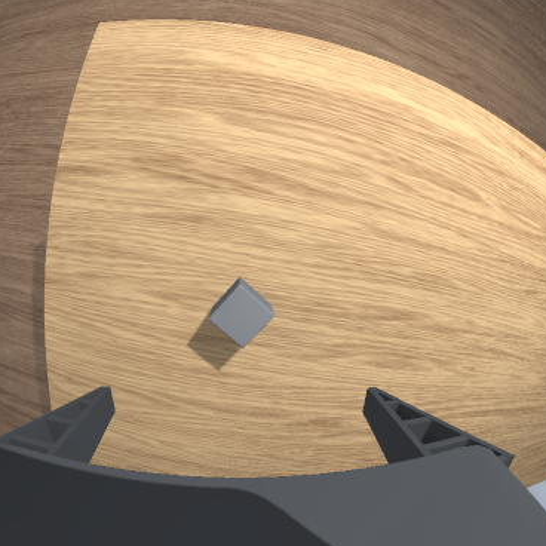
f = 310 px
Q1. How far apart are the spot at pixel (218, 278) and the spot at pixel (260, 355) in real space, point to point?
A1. 7.5 centimetres.

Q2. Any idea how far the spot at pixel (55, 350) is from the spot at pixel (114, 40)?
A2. 29.9 centimetres.

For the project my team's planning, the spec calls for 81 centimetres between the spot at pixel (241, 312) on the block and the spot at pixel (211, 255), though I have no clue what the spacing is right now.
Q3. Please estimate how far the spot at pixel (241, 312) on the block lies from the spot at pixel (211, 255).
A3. 5.5 centimetres.

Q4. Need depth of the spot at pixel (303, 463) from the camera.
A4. 28.2 centimetres.

